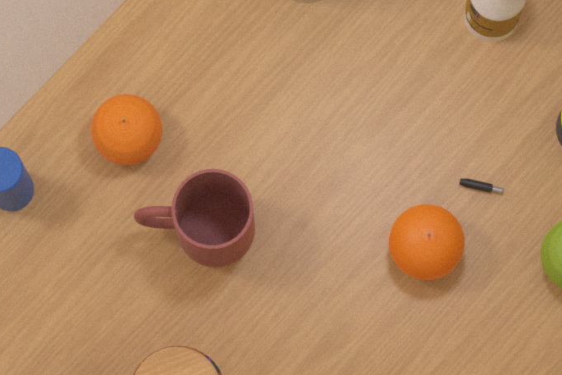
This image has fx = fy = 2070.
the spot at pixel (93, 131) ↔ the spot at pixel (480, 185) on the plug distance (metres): 0.4
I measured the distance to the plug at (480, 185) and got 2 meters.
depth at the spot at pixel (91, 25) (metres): 2.8
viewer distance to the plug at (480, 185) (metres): 2
